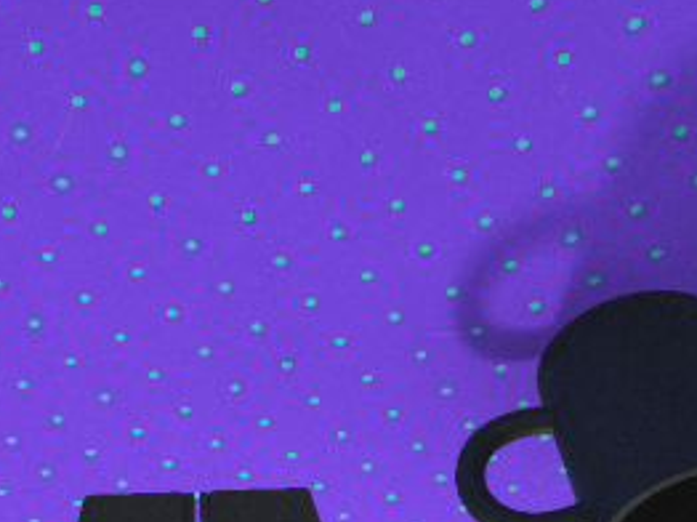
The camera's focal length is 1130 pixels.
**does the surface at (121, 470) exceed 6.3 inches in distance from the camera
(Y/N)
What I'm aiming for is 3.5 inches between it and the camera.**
Y

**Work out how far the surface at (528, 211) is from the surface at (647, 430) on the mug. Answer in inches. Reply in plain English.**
Roughly 3 inches in a straight line.

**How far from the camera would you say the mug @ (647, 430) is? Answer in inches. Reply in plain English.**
I'd say 14.1 inches.

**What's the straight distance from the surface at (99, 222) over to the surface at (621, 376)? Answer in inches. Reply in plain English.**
It comes to 6.8 inches.

